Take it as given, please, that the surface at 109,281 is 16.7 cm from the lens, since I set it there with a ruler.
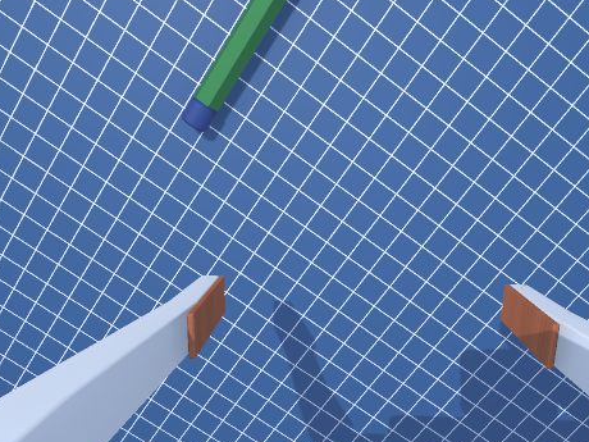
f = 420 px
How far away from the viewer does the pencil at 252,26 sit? 13.4 cm
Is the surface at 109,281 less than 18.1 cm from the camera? yes
